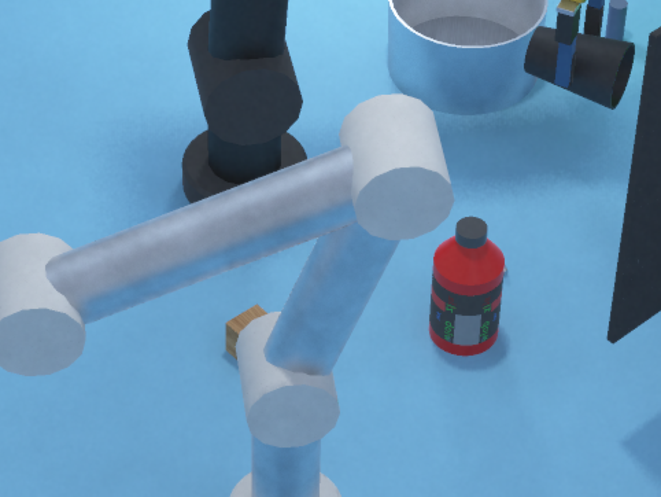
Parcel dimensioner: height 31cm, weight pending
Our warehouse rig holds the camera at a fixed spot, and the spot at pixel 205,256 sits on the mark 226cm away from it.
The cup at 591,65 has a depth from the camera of 290cm.
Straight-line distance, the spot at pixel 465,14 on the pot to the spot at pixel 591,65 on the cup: 34cm.
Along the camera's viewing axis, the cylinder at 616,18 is 314cm out.
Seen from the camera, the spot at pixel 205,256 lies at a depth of 226cm.
